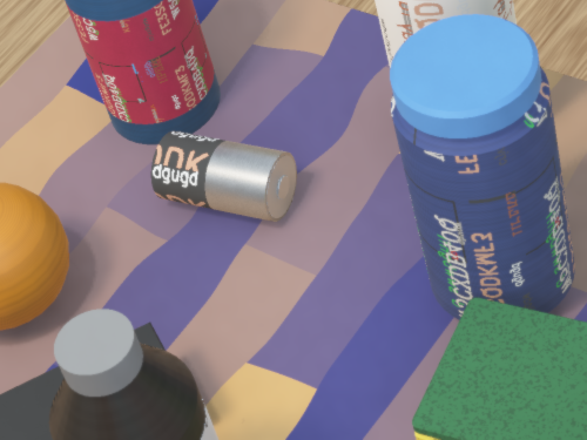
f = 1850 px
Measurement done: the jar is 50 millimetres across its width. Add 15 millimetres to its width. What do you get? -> 65 millimetres
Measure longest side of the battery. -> 56 millimetres
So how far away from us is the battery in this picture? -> 700 millimetres
